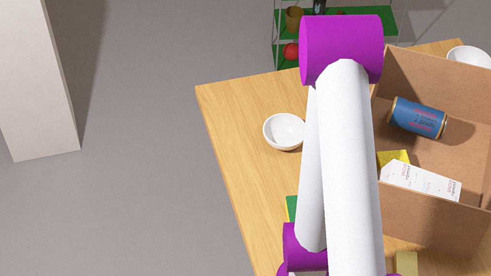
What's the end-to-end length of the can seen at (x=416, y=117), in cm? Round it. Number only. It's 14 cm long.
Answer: 14
